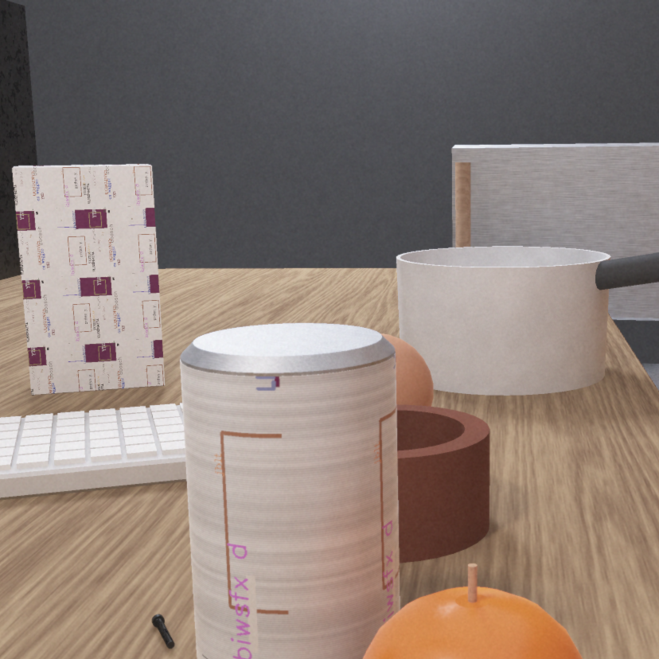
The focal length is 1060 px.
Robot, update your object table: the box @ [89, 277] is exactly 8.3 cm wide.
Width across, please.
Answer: 8.3 cm
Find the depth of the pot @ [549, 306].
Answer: 65.6 cm
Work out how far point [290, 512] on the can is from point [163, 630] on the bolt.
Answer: 10.4 cm
